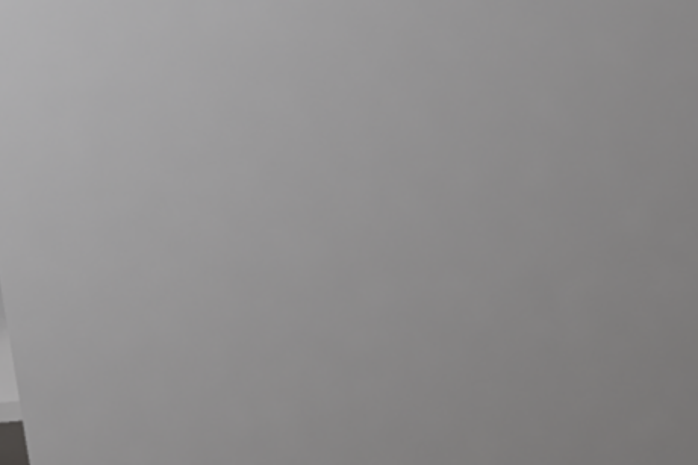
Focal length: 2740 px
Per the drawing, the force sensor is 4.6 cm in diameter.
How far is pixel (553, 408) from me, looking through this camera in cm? 85.3 cm.
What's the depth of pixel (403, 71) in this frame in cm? 77.8 cm.
